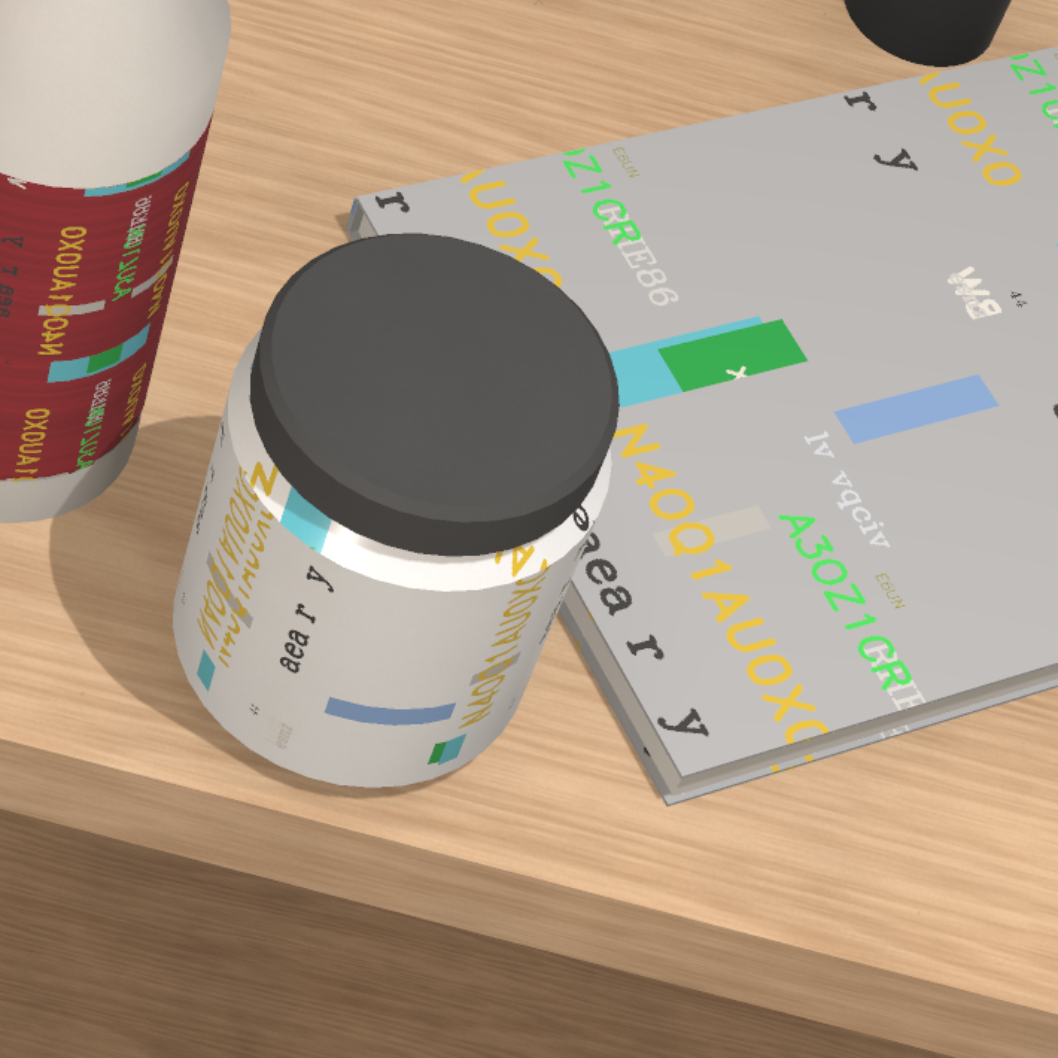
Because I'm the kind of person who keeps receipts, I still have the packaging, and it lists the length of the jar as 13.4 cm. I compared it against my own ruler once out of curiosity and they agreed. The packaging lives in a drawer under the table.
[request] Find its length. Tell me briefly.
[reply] 13.4 cm.
